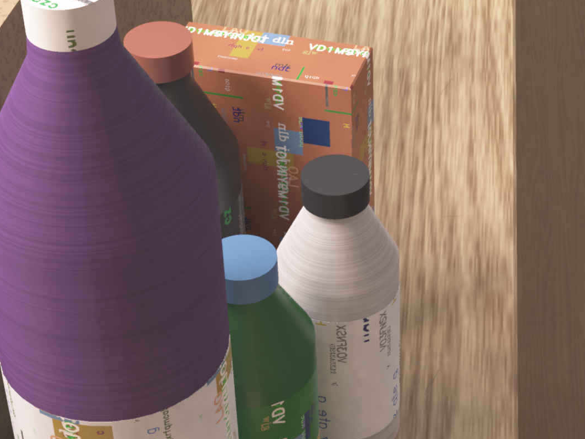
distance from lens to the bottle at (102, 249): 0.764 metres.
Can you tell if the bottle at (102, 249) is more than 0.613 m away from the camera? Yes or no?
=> Yes.
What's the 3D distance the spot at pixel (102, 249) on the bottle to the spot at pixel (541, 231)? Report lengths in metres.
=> 2.123
